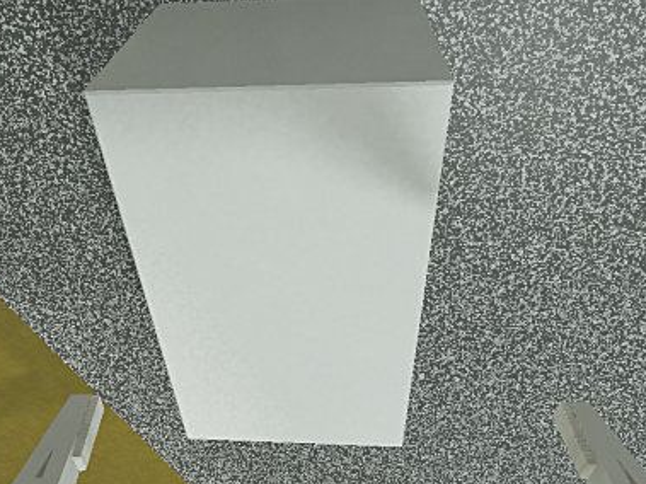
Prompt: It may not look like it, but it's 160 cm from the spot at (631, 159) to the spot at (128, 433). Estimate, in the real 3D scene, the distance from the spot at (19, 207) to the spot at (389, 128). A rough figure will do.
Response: Approximately 16 cm.

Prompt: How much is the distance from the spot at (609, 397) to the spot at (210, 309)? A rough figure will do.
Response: Approximately 22 cm.

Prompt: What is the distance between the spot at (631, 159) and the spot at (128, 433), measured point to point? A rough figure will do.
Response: 160 cm.

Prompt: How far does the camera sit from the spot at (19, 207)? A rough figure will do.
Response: Approximately 21 cm.

